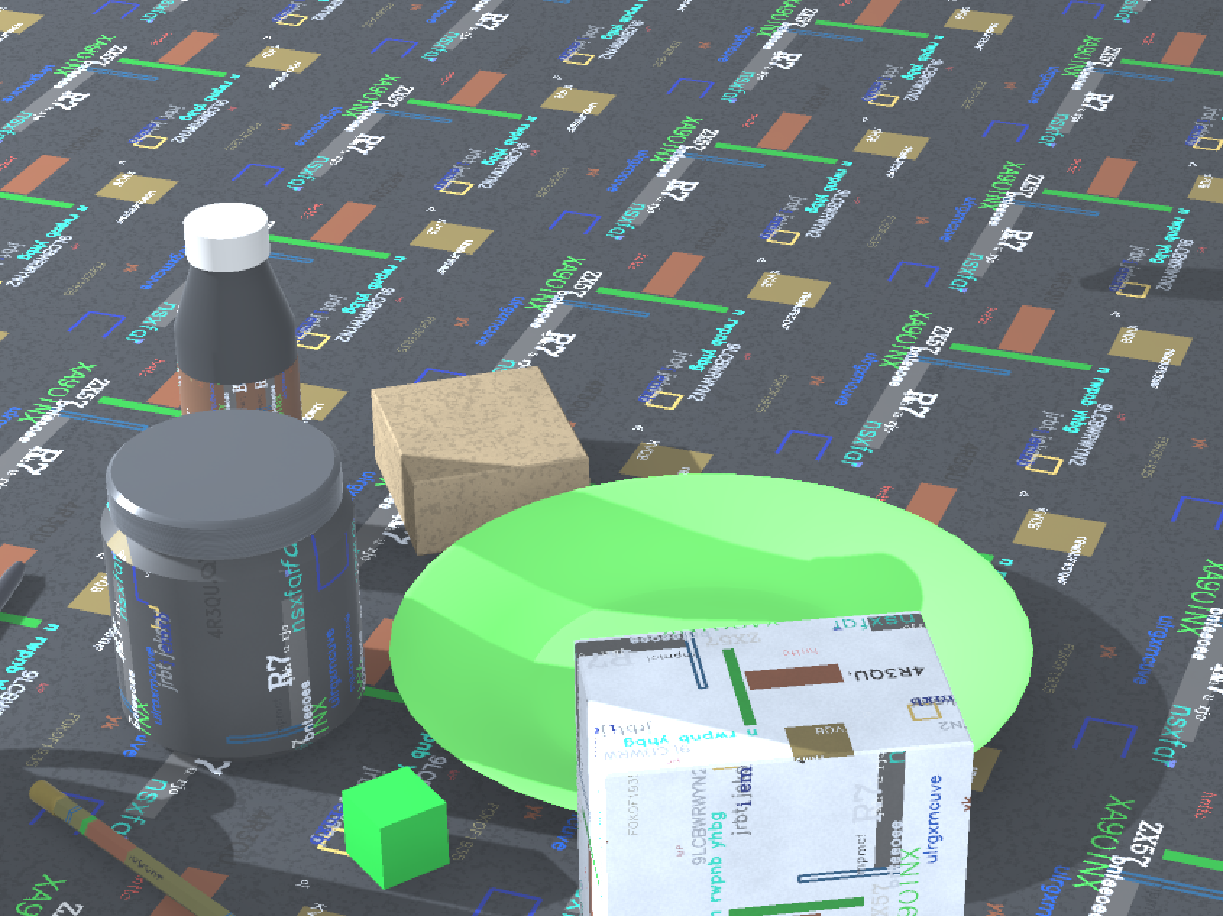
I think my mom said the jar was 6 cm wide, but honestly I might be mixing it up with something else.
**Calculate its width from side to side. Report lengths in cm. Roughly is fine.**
8

